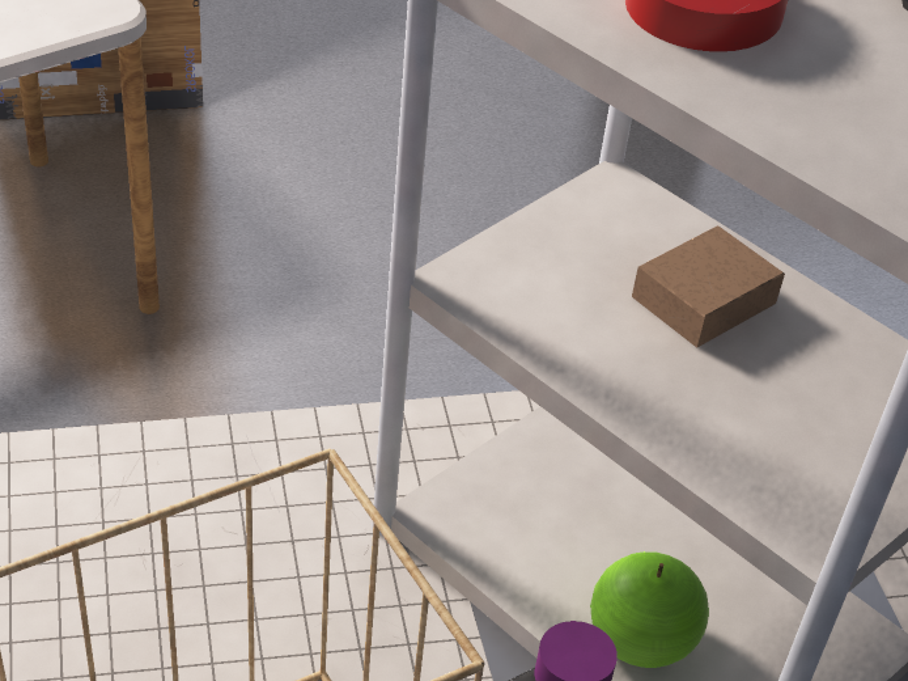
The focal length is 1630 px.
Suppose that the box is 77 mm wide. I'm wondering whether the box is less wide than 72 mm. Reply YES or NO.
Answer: NO.
